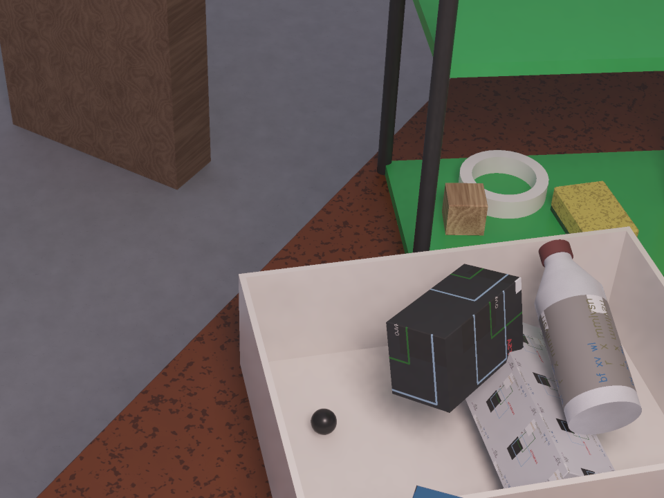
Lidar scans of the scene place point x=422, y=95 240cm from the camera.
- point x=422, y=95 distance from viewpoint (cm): 240
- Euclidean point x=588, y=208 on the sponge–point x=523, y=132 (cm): 17
